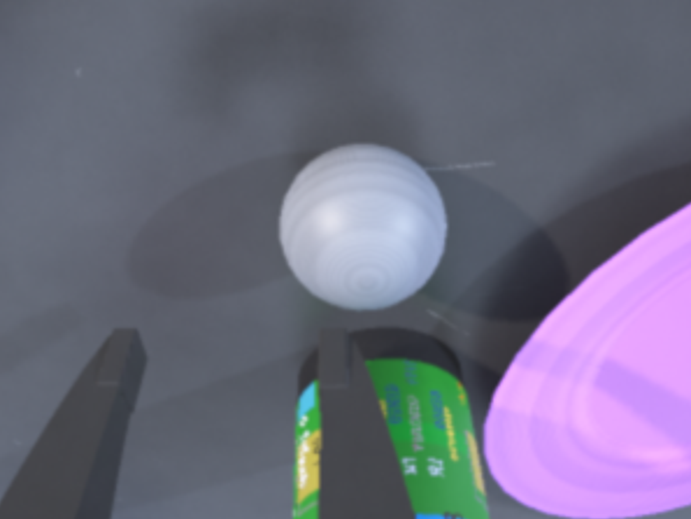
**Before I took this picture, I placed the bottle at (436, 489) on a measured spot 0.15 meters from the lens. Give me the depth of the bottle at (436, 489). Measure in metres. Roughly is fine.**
0.15 meters

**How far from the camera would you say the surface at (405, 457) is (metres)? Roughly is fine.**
around 0.16 meters

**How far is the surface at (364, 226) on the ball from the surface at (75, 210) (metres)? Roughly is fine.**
around 0.09 meters

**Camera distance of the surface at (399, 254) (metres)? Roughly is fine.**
around 0.13 meters

